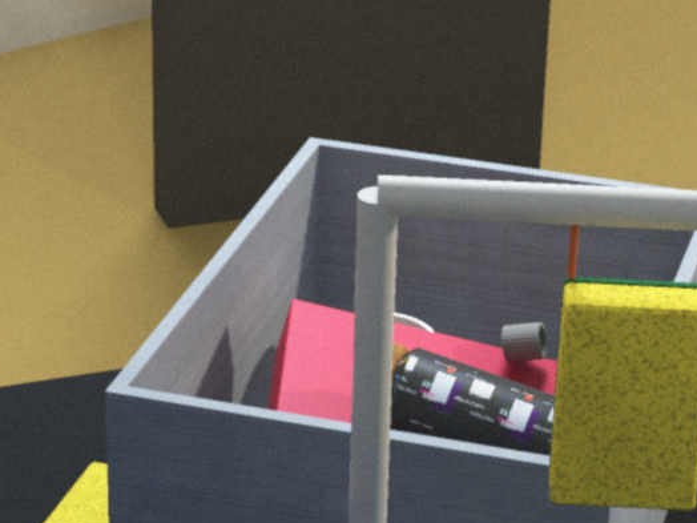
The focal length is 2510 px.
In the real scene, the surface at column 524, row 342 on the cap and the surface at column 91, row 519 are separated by 0.3 m, point to point.
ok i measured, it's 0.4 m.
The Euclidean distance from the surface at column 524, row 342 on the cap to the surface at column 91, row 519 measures 0.4 m.
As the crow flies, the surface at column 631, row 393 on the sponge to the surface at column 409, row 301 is 0.84 m.
